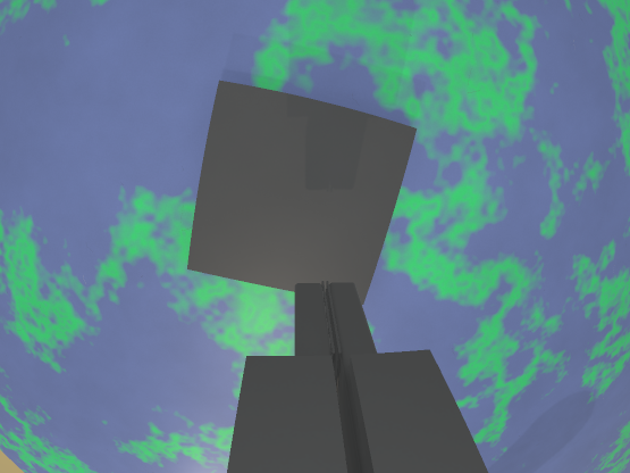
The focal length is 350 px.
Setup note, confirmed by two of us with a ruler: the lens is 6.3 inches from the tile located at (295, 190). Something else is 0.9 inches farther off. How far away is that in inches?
7.2
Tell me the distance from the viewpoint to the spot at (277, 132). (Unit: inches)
6
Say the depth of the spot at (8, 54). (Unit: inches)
5.1
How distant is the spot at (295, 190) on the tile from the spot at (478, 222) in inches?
4
